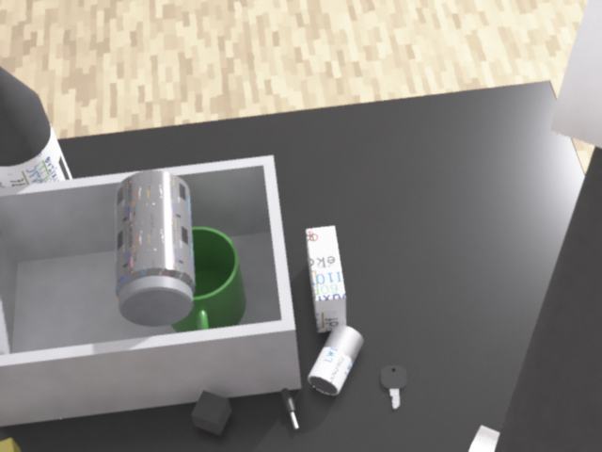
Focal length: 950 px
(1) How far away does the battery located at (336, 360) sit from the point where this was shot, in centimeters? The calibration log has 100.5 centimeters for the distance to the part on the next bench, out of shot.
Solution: about 91.5 centimeters
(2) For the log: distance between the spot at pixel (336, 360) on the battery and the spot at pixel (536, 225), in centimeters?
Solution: about 28.4 centimeters
